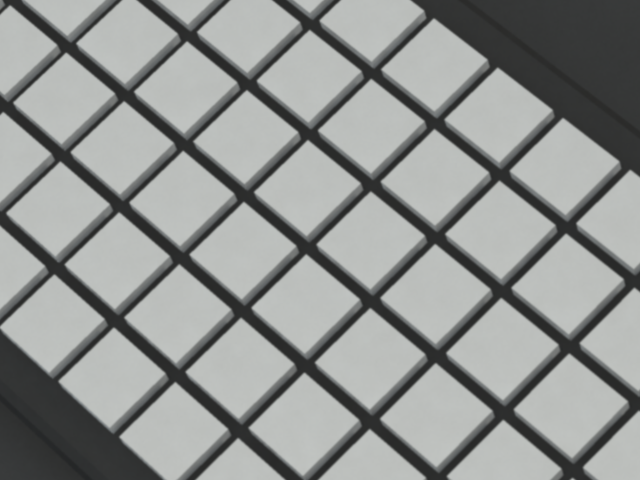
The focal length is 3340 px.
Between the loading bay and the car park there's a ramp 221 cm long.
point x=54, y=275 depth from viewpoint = 70 cm
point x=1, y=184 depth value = 71 cm
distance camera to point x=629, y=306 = 67 cm
